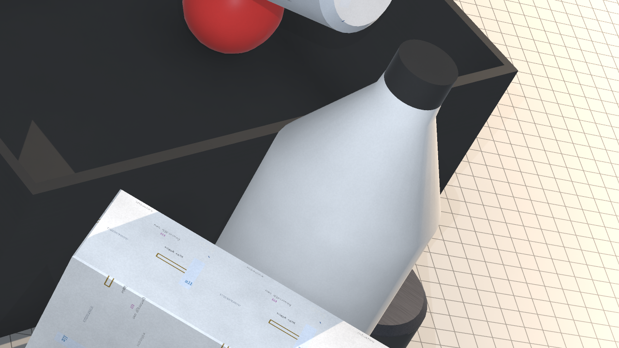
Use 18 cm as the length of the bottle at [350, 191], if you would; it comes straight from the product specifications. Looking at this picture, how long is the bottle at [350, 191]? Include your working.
Physical size = 18.0 cm (as stated)
Answer: 18.0 cm
